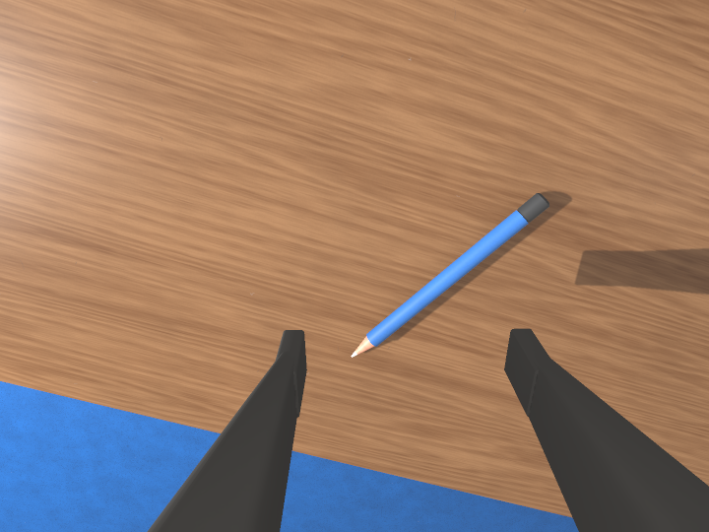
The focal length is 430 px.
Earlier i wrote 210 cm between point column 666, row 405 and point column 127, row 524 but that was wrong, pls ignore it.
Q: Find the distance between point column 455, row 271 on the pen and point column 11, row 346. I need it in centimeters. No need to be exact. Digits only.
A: 25
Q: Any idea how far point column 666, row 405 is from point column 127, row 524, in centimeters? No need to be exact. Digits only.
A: 164
